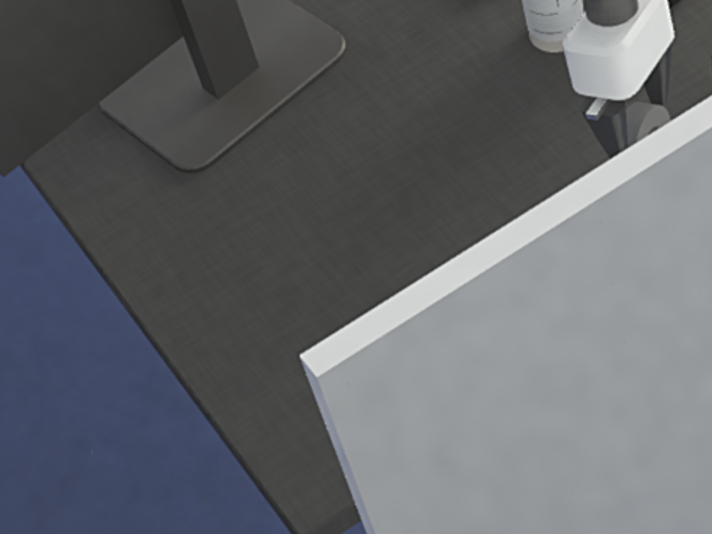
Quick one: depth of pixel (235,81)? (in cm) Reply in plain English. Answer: Somewhere near 220 centimetres.
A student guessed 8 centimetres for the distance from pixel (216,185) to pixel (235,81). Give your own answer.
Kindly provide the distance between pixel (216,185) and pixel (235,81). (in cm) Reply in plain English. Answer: That's roughly 12 centimetres.
